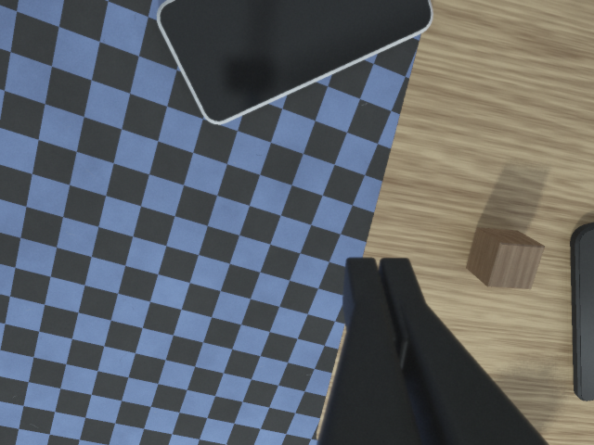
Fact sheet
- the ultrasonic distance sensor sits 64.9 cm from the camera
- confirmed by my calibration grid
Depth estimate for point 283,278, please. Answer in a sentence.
I'd say 29.4 cm.
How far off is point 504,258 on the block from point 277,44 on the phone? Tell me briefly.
Close to 19.2 cm.
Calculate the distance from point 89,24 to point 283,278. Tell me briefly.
Around 19.2 cm.
